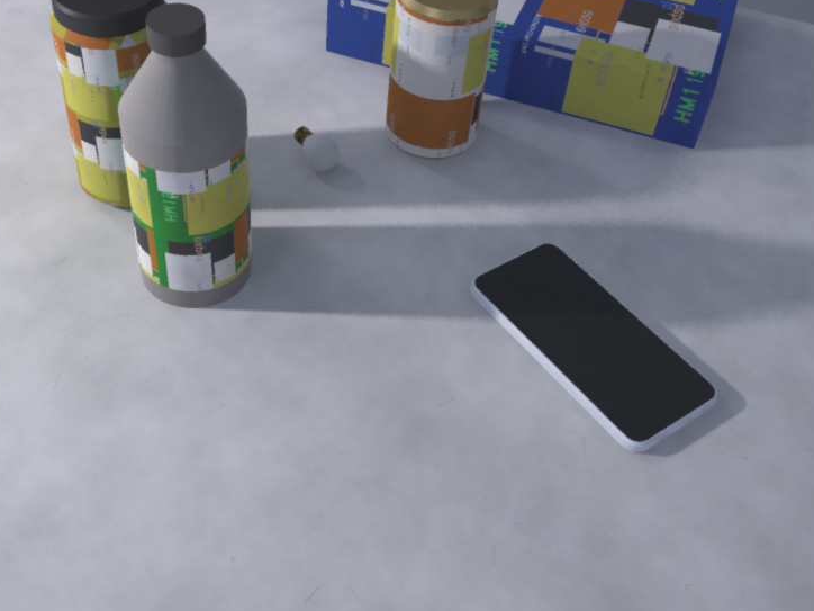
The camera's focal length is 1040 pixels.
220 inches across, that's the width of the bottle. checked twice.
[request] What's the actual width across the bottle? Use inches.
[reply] Roughly 2.6 inches. The 220 inches figure must have the wrong number or unit.
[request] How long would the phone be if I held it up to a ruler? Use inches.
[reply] About 5.7 inches
